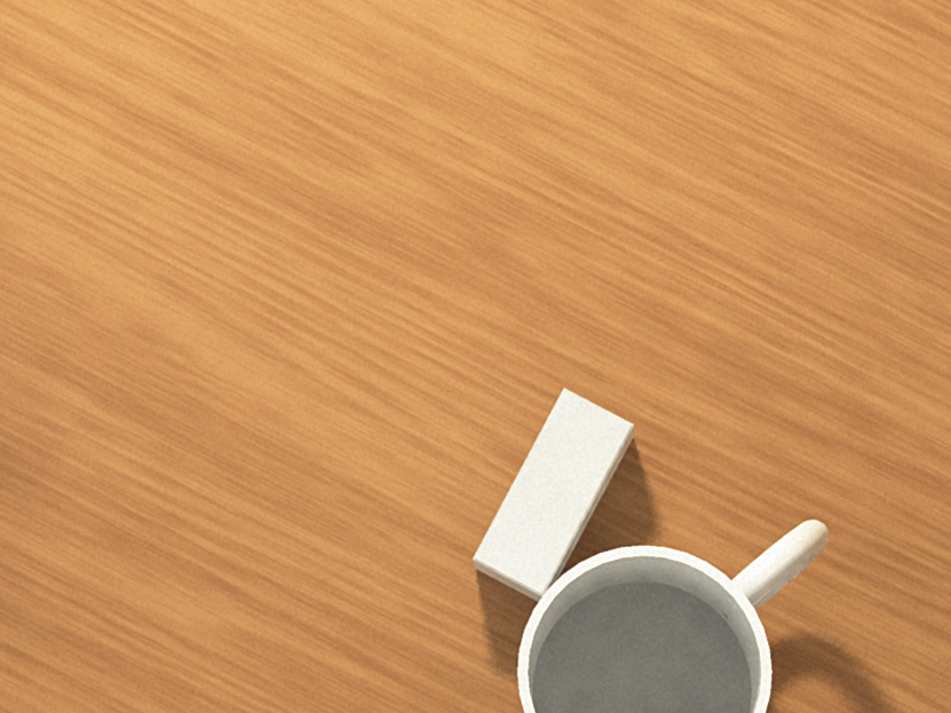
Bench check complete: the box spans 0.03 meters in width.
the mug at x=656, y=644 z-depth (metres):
1.91
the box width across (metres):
0.03
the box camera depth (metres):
1.88
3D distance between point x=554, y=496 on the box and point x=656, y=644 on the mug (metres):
0.07
